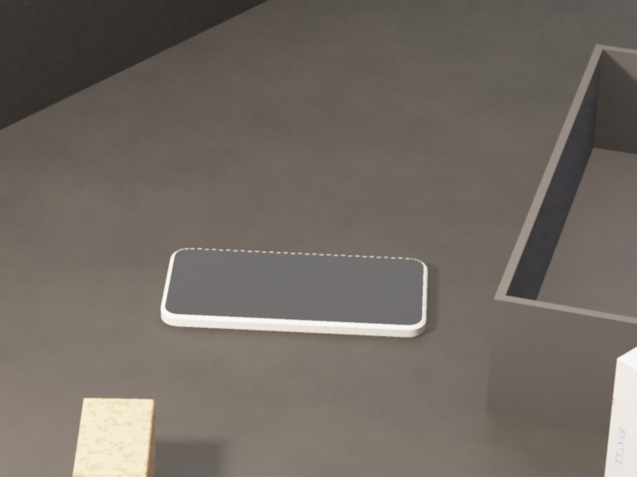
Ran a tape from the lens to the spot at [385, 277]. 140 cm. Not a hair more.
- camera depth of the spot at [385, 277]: 140 cm
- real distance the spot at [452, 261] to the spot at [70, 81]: 45 cm
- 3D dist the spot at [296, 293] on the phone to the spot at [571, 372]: 19 cm
